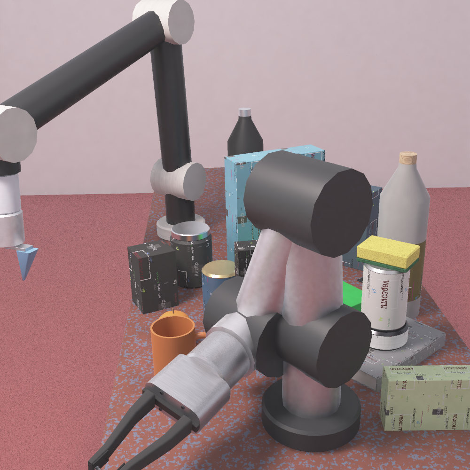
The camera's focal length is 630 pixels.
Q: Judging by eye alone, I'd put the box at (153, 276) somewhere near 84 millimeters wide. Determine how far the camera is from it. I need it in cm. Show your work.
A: Real size ≈ 9.4 cm
Endpoints: (130, 279), (176, 274)
Size in the image = sqrt((176 - 130)^2 + (279 - 274)^2) = 46 px
Distance = focal length * real size / size in the image = 630 * 9.4 / 46 = 128.7 cm
